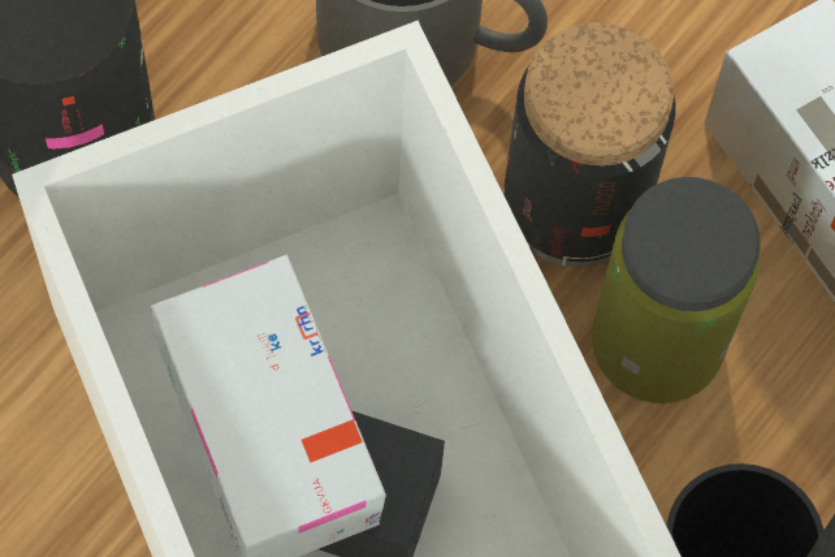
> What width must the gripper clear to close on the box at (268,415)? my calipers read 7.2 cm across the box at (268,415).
7.2 cm.
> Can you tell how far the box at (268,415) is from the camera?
109.9 cm.
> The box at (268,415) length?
13.2 cm.
